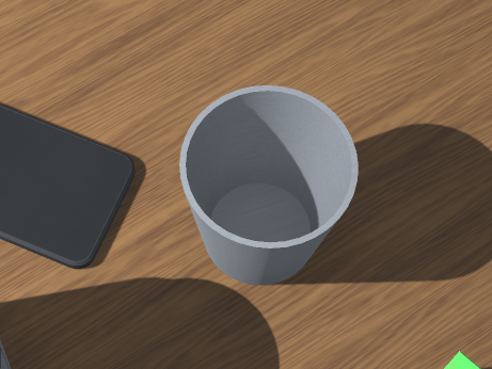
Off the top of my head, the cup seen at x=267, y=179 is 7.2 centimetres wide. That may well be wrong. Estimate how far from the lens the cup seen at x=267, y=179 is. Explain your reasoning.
Physical size ≈ 8.3 cm
Edges: (191, 125), (329, 230)
Apparent size = √((329 - 191)² + (230 - 125)²) = 173 px
Focal length ≈ 1480 px
Distance from the camera = focal length × physical size / apparent size = 1480 × 8.3 / 173 = 71.0 cm
